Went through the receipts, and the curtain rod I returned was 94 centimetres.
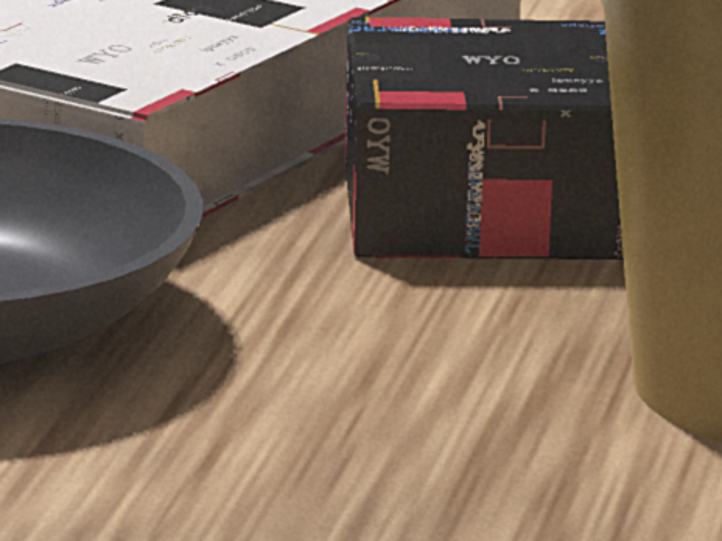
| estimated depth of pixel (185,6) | 74.8 centimetres |
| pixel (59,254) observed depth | 67.9 centimetres |
